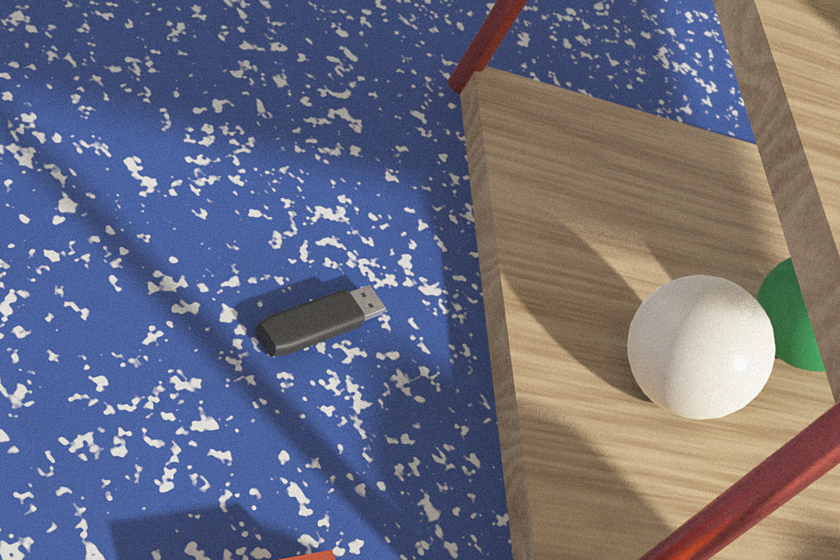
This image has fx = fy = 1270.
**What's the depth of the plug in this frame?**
The camera sees the plug at a depth of 47.6 cm.

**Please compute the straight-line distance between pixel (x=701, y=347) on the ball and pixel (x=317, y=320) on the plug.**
A straight line from pixel (x=701, y=347) on the ball to pixel (x=317, y=320) on the plug would be 14.3 cm long.

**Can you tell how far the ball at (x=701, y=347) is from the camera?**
The camera is separated from the ball at (x=701, y=347) by 47.4 cm.

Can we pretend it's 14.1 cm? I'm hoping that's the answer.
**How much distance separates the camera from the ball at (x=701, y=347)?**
The camera is separated from the ball at (x=701, y=347) by 47.4 cm.

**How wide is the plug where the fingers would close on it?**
The span of the plug from edge to edge is 1.6 cm.

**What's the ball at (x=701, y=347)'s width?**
Measured across, the ball at (x=701, y=347) comes to 5.5 cm.

